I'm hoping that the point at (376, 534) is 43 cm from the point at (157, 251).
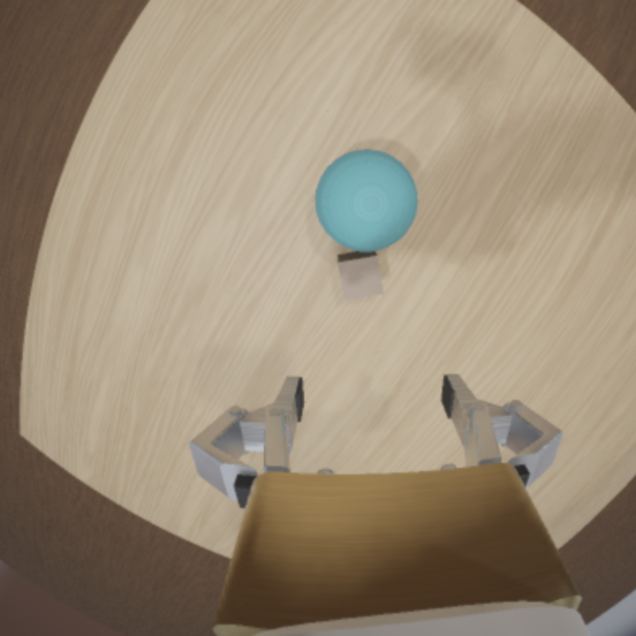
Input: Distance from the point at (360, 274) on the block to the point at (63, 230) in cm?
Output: About 27 cm.
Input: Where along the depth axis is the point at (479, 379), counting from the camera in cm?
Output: About 30.9 cm.
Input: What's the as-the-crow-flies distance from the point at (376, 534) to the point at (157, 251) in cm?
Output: About 27.2 cm.
